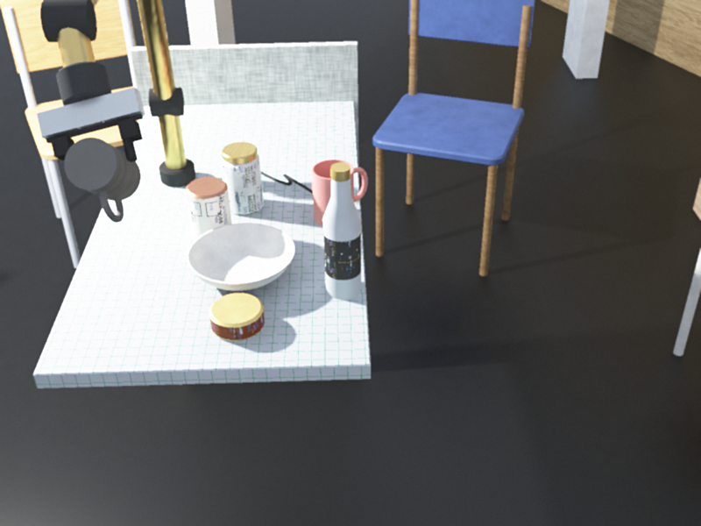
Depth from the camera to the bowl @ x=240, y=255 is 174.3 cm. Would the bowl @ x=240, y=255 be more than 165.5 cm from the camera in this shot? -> yep
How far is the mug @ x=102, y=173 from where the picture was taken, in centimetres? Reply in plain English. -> The camera is separated from the mug @ x=102, y=173 by 124.2 cm.
